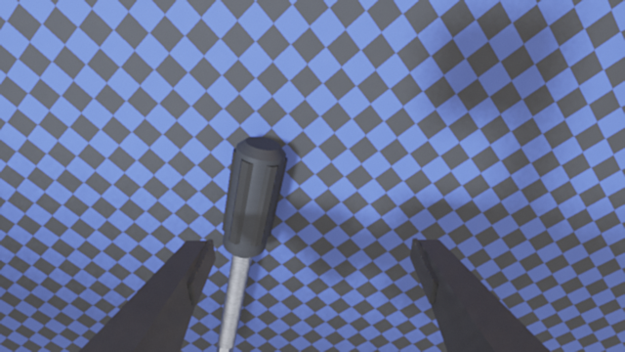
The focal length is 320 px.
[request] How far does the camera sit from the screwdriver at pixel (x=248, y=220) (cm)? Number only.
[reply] 13.2
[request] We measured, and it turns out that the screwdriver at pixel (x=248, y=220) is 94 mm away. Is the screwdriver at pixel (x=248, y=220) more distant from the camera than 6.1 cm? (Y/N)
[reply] Y.
